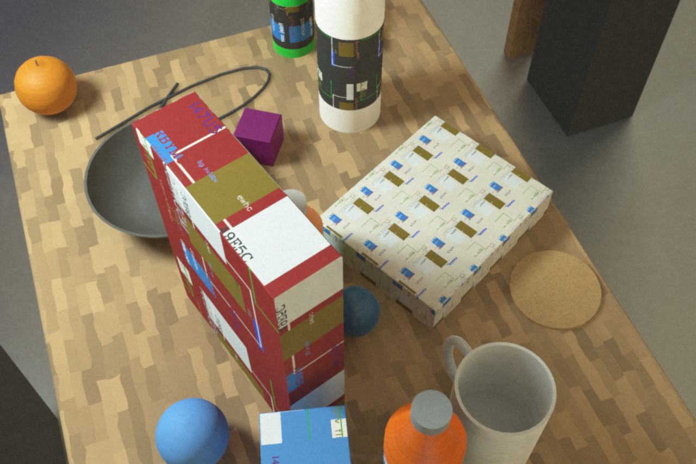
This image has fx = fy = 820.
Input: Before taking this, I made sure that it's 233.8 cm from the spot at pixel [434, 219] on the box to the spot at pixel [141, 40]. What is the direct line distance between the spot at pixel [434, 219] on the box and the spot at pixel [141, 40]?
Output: 233.8 cm.
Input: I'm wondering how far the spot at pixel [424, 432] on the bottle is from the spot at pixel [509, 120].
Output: Around 229.3 cm.
